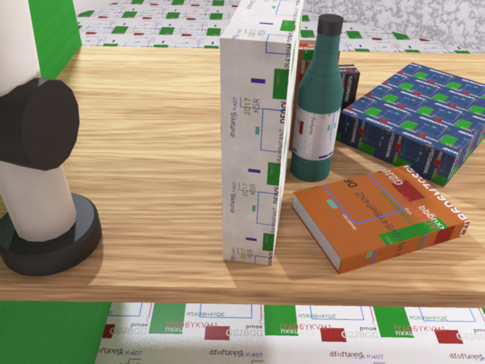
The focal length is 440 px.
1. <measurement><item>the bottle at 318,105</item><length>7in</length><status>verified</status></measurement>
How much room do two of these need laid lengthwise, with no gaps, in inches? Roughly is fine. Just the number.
14
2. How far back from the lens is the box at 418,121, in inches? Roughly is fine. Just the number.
21
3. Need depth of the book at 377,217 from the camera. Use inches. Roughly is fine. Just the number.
17
